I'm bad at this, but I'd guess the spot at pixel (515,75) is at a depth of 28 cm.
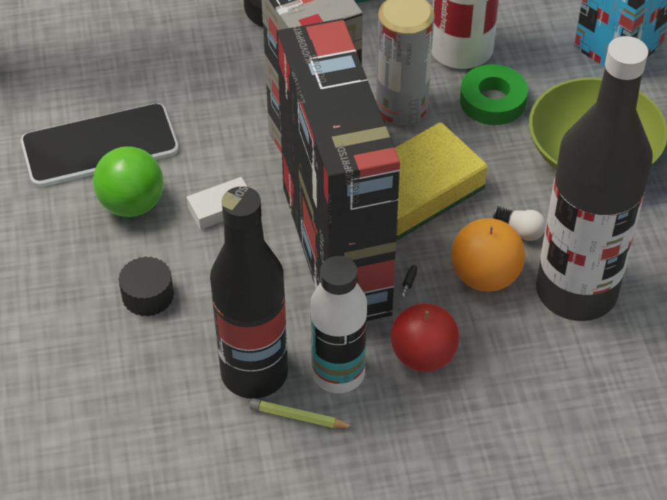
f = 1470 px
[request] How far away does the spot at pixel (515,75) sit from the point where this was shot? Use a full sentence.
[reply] Seen from the camera, the spot at pixel (515,75) lies at a depth of 150 cm.
